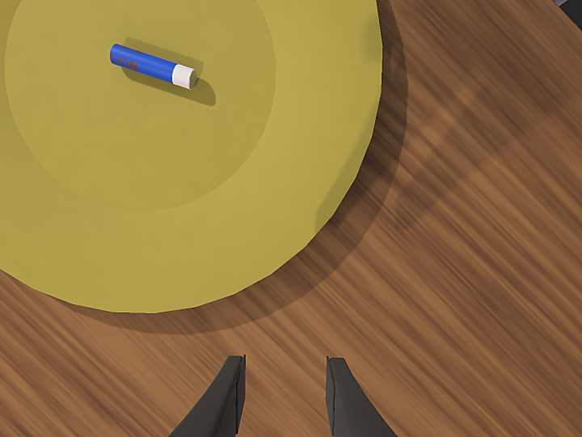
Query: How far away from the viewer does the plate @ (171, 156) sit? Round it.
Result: 0.21 m
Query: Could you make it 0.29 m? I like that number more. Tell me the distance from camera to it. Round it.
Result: 0.21 m
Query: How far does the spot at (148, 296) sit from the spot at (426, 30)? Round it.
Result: 0.21 m
